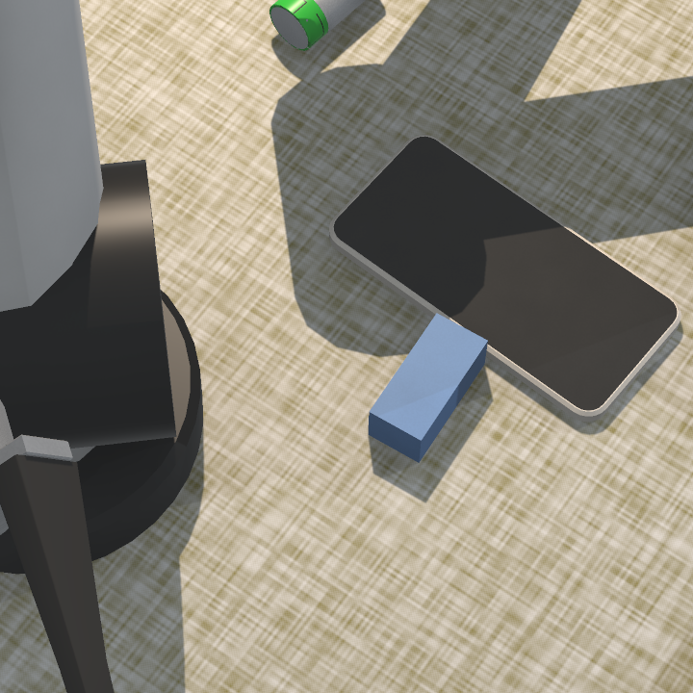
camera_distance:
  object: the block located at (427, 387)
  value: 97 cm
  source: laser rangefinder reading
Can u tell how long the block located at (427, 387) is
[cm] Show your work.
Depth ≈ 97.0 cm (given)
Edges: (388, 444), (465, 329)
Apparent size = √((465 - 388)² + (444 - 329)²) = 138 px
Focal length ≈ 2300 px
Real size = depth × apparent size / focal length = 97.0 × 138 / 2300 = 5.8 cm
